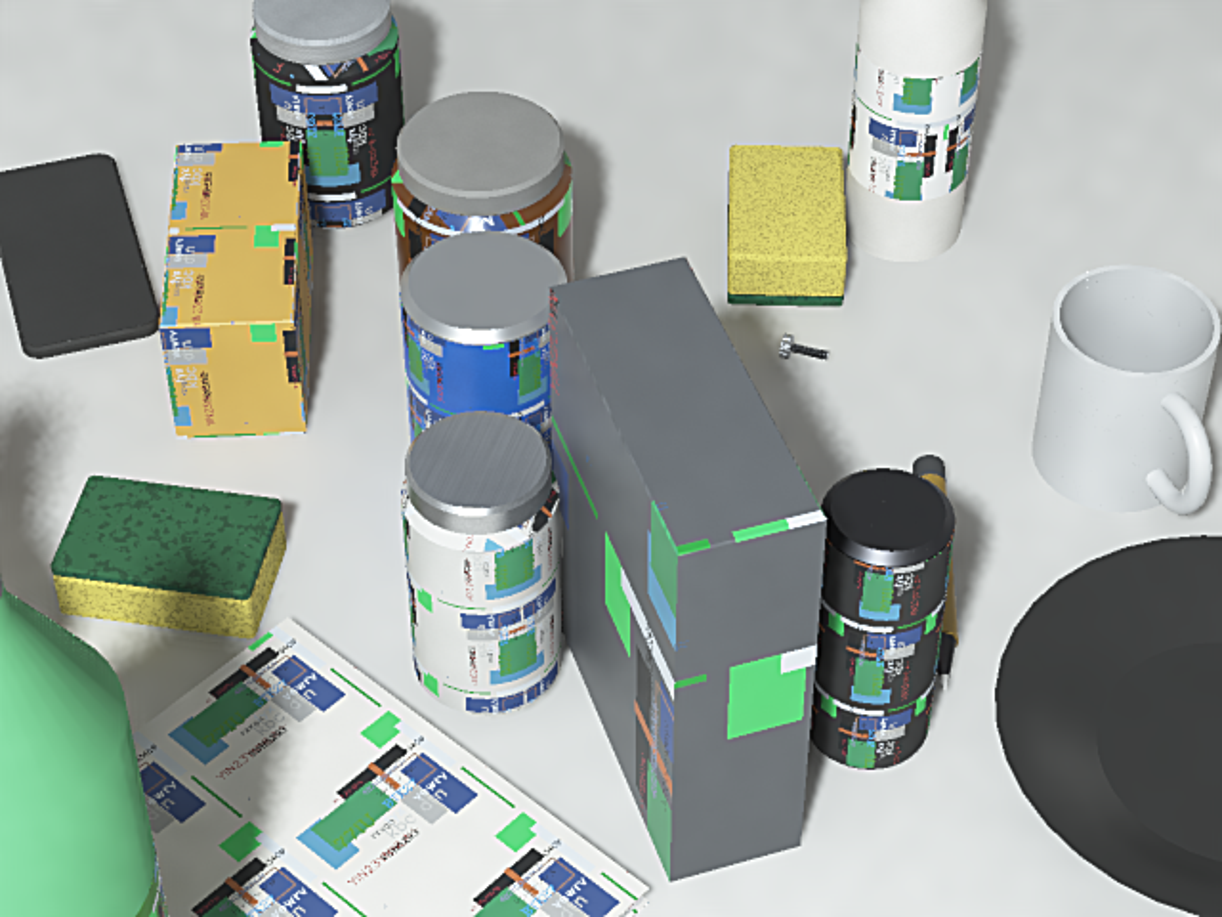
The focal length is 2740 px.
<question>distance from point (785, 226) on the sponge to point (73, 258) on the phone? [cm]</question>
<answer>35.5 centimetres.</answer>
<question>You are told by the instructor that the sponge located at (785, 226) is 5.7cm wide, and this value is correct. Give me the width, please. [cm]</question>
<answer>5.7 centimetres.</answer>
